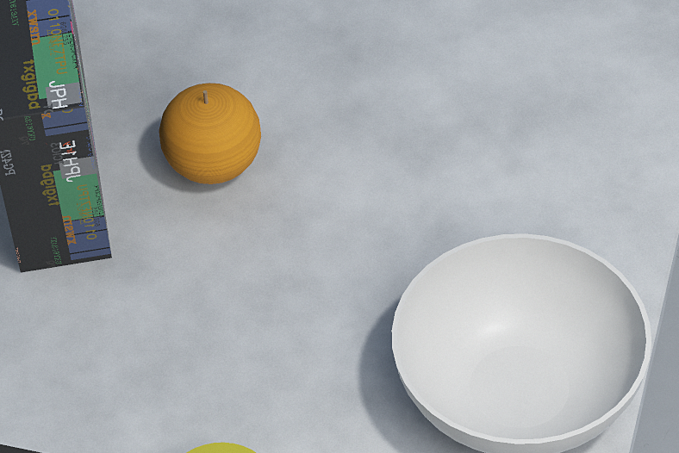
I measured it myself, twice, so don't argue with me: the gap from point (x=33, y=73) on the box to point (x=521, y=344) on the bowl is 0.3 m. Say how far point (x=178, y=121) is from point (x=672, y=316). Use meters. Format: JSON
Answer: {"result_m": 0.8}
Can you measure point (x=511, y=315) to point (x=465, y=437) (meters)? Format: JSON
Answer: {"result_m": 0.1}
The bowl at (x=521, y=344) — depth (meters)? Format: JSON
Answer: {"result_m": 1.3}
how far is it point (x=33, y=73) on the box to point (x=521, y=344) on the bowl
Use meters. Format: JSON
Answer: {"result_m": 0.3}
